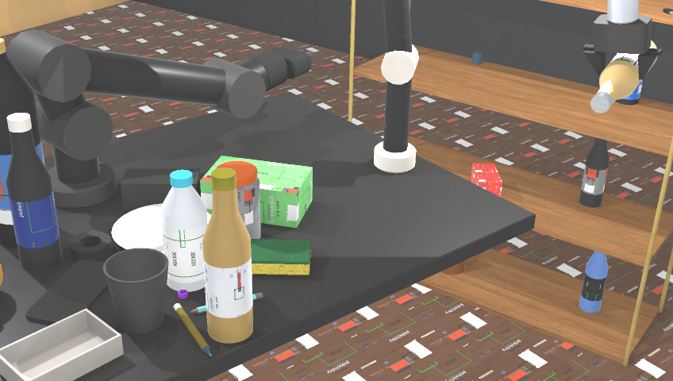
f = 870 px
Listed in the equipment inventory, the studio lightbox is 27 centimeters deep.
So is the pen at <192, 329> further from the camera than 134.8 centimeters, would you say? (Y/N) N
